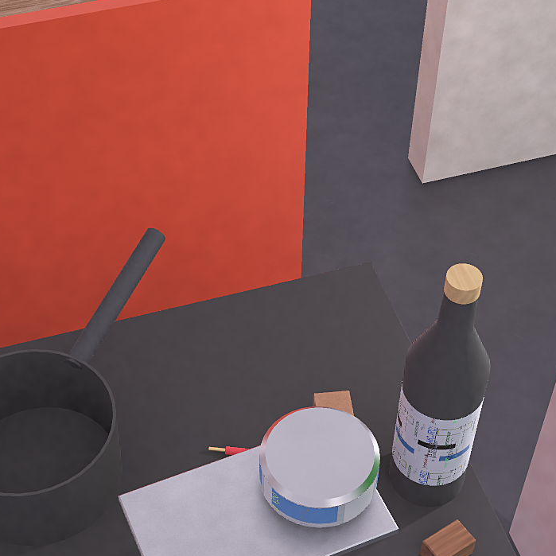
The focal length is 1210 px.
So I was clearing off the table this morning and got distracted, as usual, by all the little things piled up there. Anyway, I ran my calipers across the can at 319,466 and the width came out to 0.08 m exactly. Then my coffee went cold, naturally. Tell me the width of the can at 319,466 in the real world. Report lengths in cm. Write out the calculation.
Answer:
Physical size = 8.0 cm, as given
Answer: 8.0 cm
